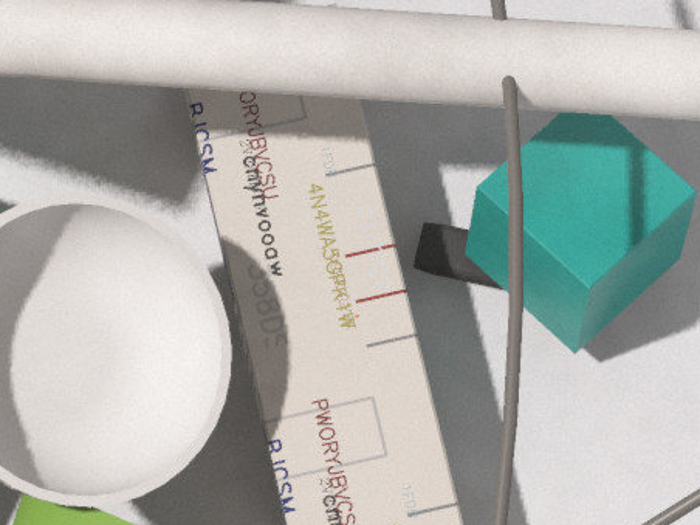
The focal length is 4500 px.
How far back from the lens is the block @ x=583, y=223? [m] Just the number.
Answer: 1.28
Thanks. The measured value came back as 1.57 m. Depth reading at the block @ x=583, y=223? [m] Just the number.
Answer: 1.57
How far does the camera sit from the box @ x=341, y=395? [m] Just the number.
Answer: 1.57
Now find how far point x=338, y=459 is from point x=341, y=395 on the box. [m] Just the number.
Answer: 0.02
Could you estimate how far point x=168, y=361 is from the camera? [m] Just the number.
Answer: 1.56
